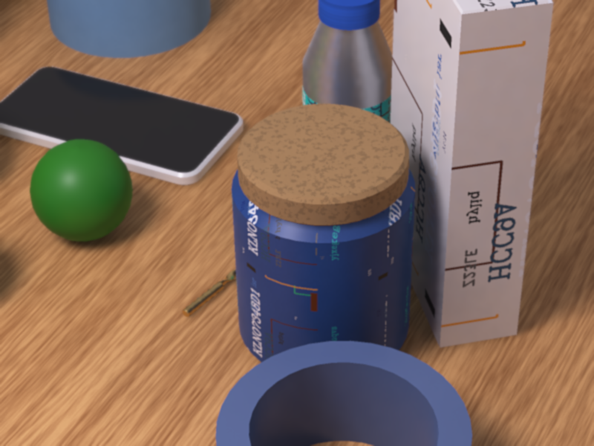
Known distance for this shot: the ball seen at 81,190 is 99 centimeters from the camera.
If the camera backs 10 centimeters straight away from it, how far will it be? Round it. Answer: 109 centimeters
